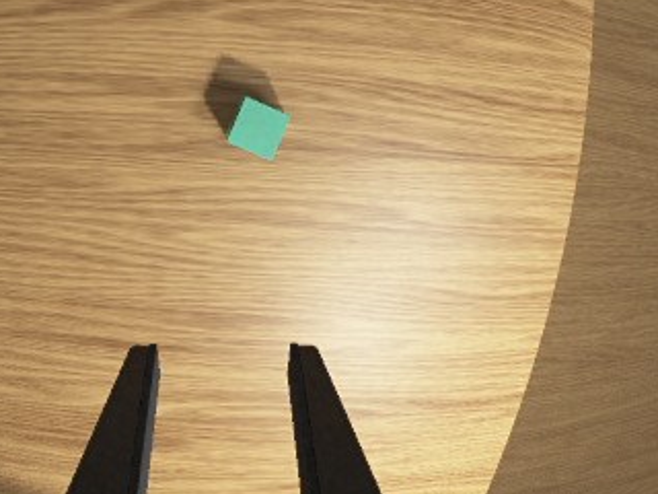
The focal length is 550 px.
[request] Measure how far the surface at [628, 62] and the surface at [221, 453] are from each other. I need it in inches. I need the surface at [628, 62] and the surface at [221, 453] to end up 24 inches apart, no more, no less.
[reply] 49.4
